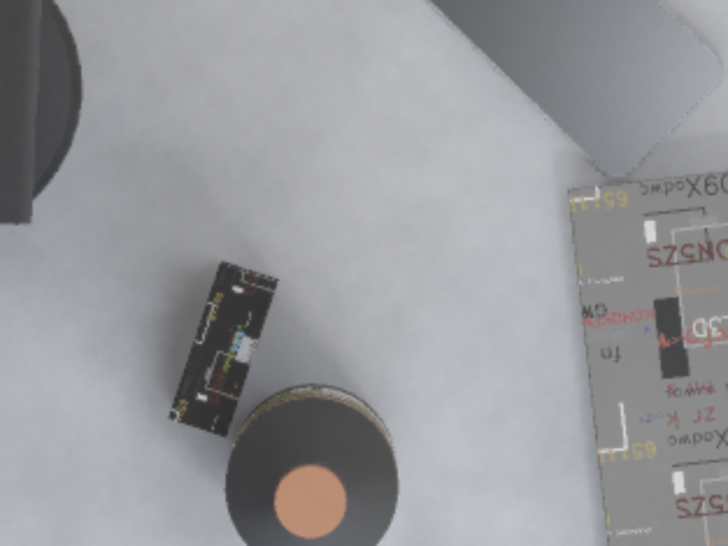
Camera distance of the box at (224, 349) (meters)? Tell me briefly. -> Roughly 3.47 m.
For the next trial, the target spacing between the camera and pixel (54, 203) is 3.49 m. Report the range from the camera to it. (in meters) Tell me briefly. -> Roughly 3.56 m.
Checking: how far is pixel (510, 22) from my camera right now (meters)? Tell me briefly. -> Around 3.55 m.
